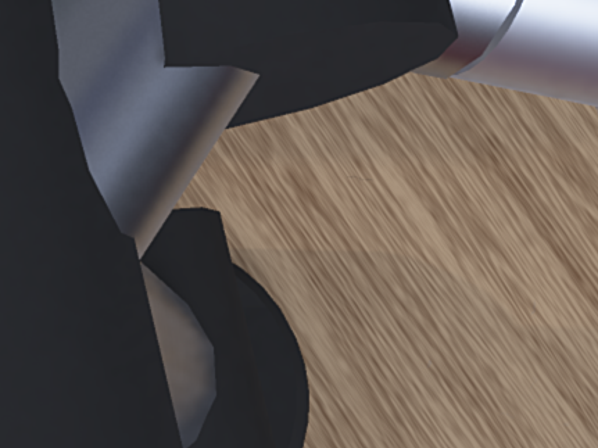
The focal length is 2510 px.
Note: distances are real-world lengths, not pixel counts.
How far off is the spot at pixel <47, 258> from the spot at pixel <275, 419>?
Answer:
18.5 in.
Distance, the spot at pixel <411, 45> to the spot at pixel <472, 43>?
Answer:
1 in.
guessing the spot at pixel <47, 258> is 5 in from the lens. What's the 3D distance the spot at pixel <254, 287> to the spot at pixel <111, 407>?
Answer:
18.5 in.
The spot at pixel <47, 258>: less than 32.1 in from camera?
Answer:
Yes.
